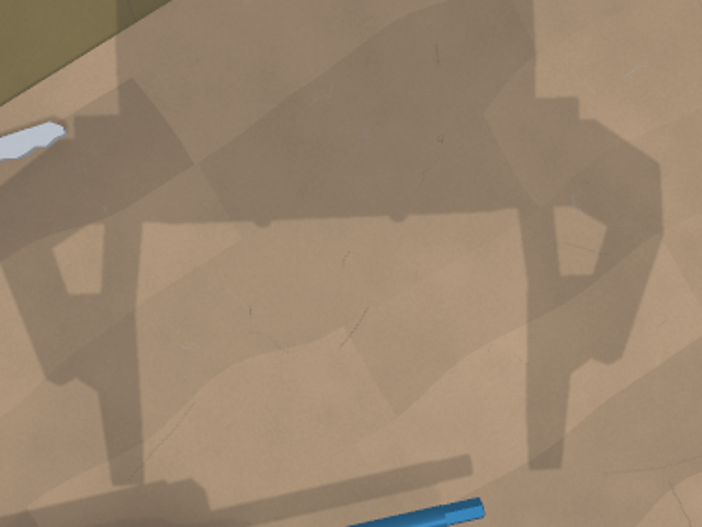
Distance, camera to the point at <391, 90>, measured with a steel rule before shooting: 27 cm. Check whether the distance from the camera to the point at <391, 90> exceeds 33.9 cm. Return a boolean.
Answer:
false
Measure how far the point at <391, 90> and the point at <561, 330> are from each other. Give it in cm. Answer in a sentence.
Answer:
I get 10.5 cm.
